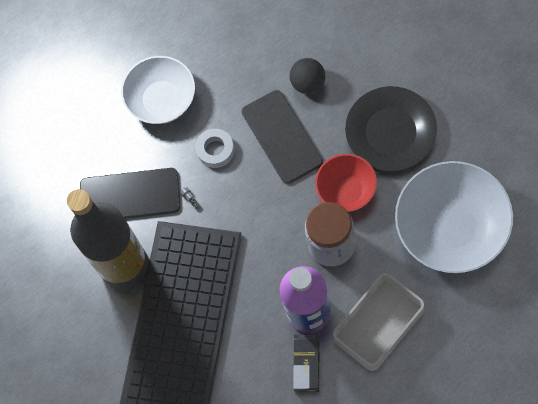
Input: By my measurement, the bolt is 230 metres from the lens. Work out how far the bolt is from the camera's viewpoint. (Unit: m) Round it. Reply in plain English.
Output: It looks closer to 1.9 metres, so I'd double-check that 230 metres.
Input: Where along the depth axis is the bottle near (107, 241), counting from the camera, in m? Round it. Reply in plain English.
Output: Close to 1.7 metres.
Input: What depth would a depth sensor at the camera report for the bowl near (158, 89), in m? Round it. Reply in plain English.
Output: Its depth is about 2 metres.
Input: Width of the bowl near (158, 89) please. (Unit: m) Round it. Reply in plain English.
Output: 0.1 metres or so.
